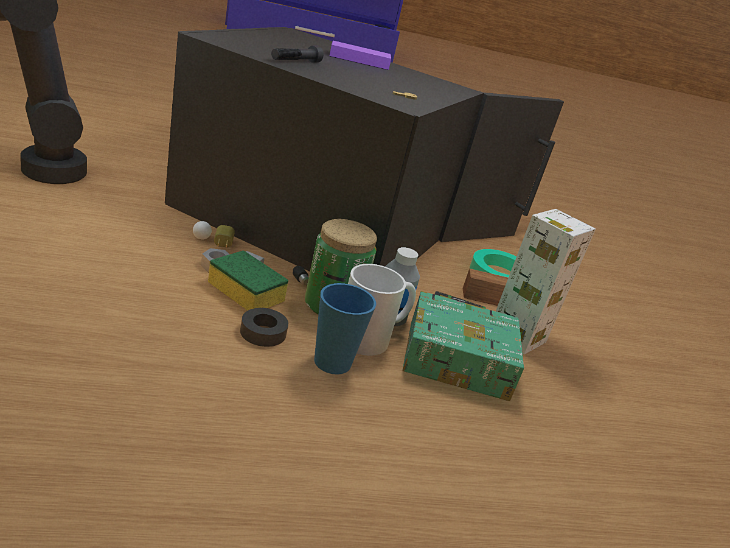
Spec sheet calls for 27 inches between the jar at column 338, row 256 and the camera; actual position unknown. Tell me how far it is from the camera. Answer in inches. 33.8
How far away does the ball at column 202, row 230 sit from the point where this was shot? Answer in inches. 39.8
